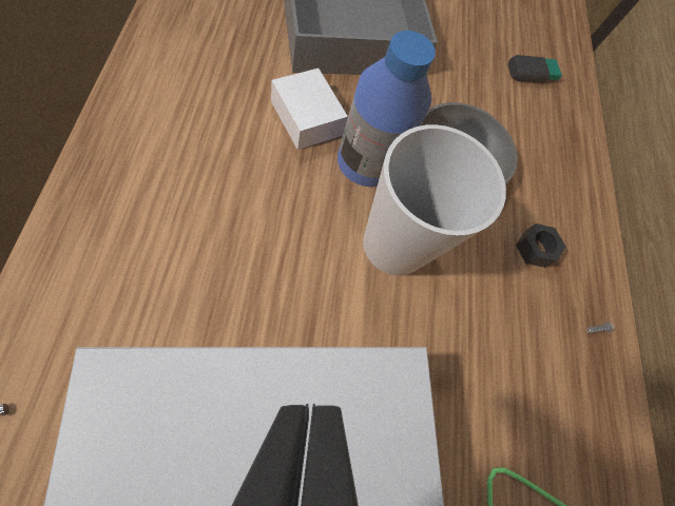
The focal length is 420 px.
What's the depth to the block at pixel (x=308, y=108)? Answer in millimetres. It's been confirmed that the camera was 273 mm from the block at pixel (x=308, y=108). 273mm
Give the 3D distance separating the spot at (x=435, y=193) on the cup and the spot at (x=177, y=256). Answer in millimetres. 154mm
